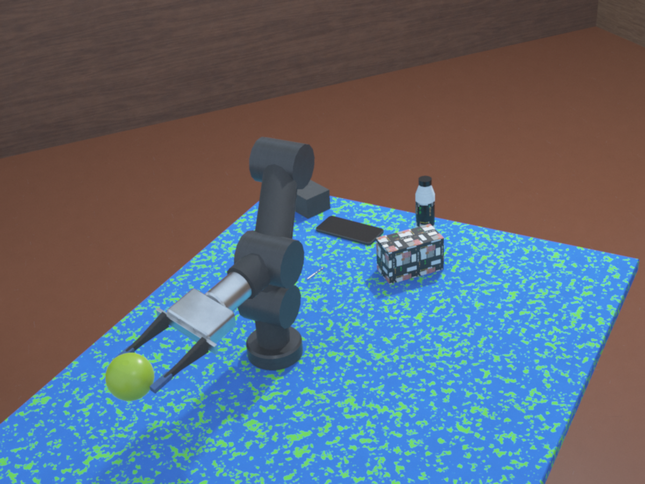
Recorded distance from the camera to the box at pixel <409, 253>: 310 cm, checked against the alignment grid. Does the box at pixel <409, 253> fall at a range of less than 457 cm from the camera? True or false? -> true
